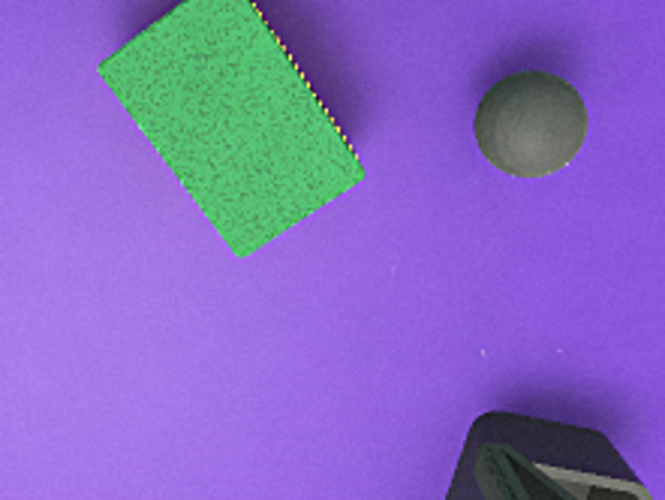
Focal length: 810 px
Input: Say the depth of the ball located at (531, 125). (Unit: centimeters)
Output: 29 centimetres
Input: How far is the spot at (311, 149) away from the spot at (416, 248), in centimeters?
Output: 8.2 centimetres
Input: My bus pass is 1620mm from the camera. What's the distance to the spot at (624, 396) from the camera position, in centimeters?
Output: 37.8 centimetres
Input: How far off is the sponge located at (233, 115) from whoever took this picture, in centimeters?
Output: 27.4 centimetres
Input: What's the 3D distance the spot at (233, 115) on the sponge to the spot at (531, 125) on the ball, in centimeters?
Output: 10.4 centimetres
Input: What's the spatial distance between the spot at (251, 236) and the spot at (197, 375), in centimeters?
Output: 9.1 centimetres
